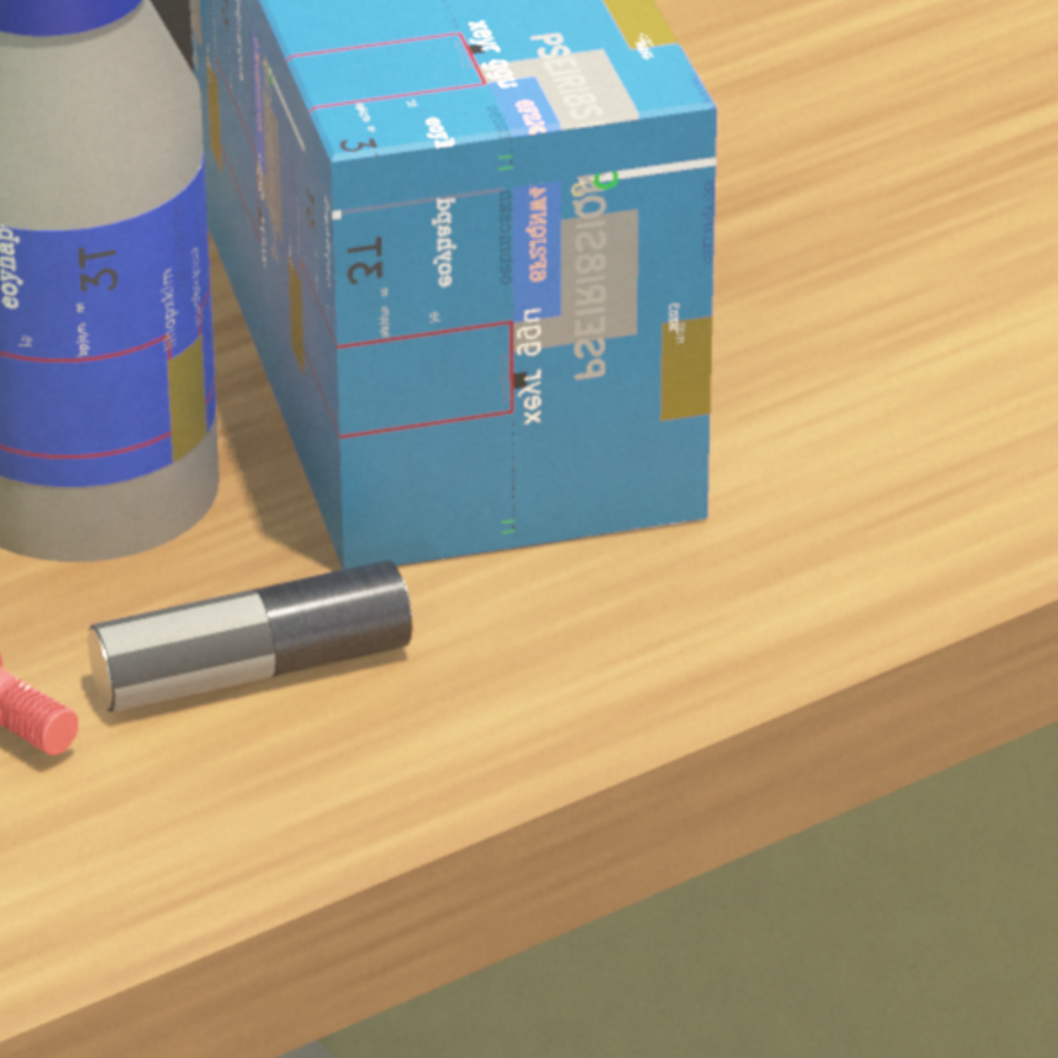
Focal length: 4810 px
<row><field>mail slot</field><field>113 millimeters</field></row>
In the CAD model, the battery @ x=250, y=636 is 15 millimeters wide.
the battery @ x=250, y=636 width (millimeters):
15
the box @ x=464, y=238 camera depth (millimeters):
803
